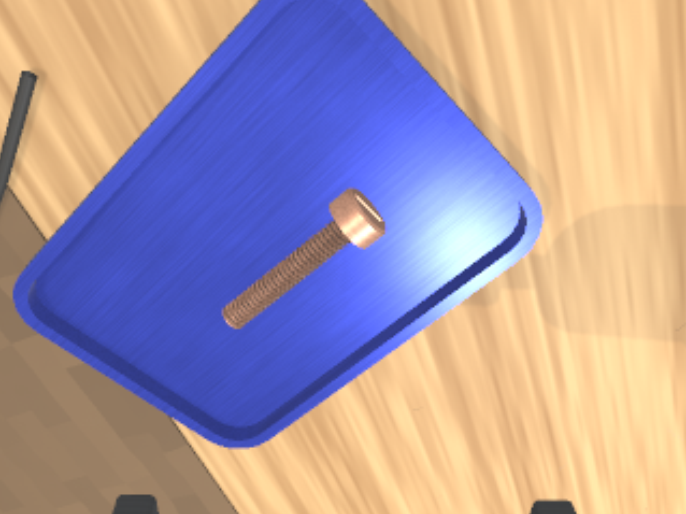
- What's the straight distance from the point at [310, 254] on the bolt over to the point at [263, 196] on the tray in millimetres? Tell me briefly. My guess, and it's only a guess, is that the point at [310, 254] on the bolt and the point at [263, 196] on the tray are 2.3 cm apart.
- Somewhere around 25 mm.
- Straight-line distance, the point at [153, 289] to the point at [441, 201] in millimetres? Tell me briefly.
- About 108 mm apart.
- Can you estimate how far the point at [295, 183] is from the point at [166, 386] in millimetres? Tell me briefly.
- Close to 106 mm.
